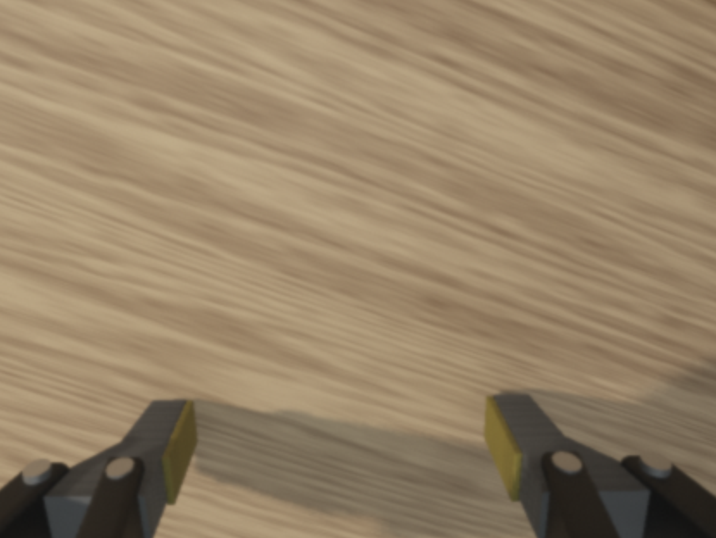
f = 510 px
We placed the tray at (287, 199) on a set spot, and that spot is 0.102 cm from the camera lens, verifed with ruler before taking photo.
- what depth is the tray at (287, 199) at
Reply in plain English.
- About 0.102 m, going by the photo. Is 0.102 cm a typo?
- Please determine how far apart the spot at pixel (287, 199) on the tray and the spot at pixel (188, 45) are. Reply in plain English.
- Roughly 0.035 m.
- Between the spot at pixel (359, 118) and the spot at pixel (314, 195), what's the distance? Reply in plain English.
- It's about 0.018 m.
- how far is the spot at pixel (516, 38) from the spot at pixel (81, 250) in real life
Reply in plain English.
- It's about 0.096 m.
